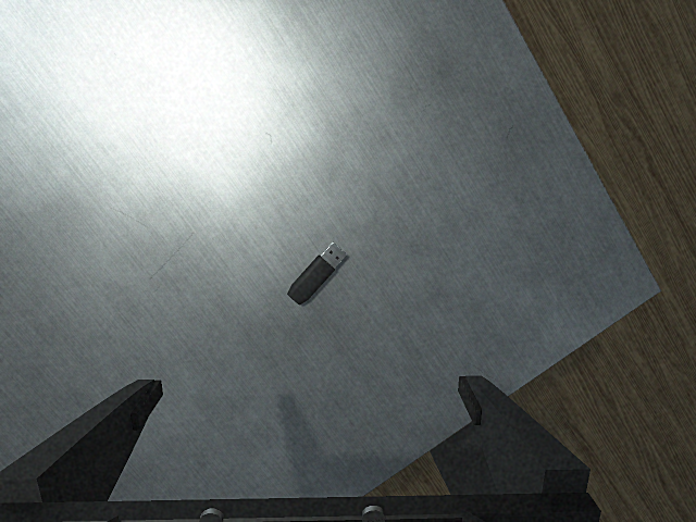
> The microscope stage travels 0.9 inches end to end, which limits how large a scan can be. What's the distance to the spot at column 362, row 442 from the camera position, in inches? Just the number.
12
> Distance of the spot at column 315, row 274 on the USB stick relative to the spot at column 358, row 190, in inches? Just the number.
2
